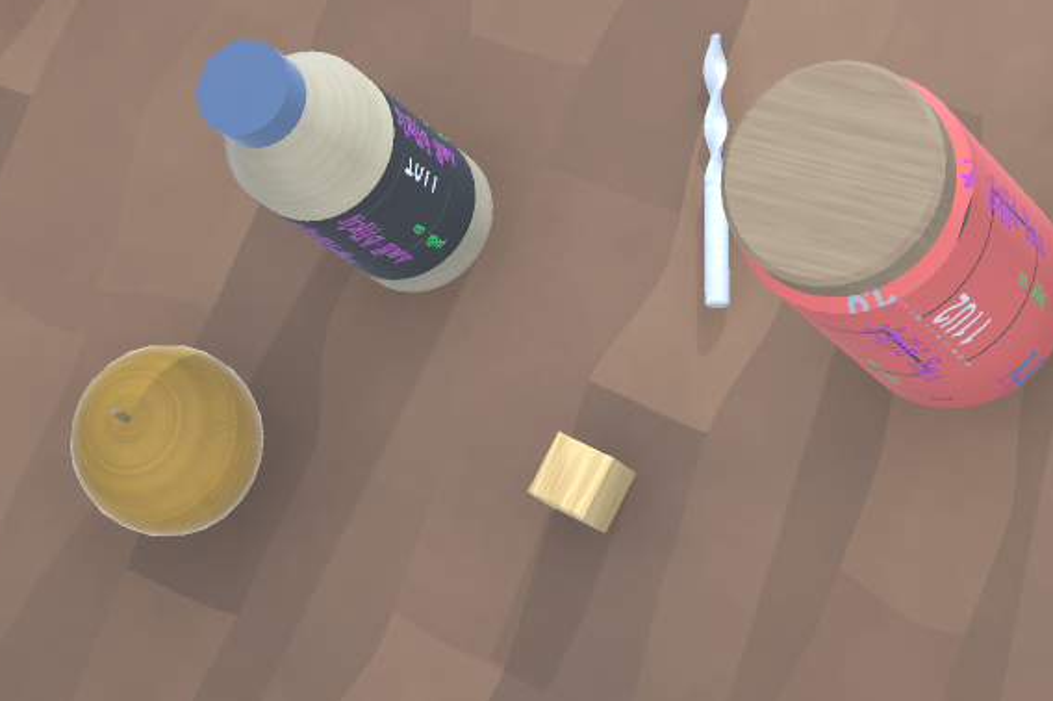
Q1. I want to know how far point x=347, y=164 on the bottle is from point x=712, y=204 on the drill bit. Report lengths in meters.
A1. about 0.13 m

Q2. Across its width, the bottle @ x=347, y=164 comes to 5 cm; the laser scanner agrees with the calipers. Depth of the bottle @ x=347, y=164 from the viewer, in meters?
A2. about 1.35 m

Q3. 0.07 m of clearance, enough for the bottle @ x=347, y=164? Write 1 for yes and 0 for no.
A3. 1

